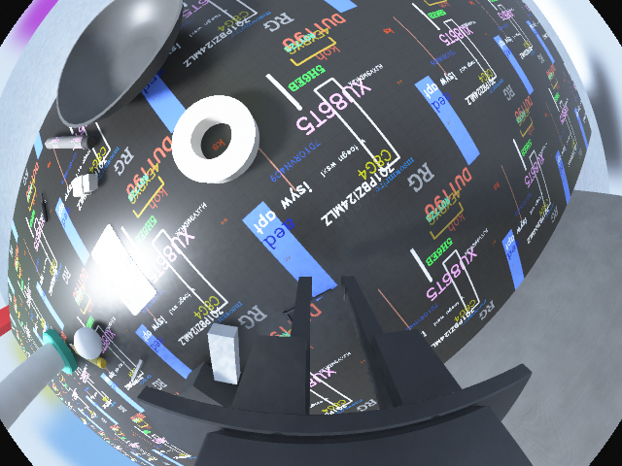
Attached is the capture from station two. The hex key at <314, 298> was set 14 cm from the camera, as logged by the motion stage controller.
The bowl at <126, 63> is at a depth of 9.7 cm.
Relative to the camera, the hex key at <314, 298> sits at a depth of 14 cm.
